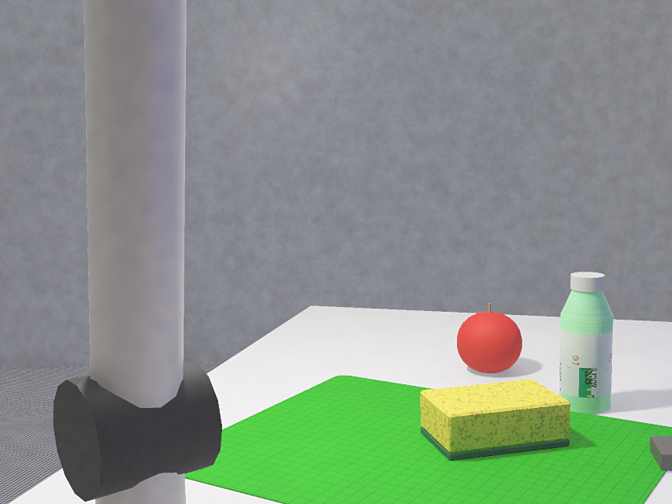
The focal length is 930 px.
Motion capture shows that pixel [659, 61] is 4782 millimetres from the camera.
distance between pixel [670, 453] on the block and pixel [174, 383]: 469 millimetres
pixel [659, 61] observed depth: 4782 millimetres
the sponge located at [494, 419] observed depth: 856 millimetres
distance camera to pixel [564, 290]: 4939 millimetres
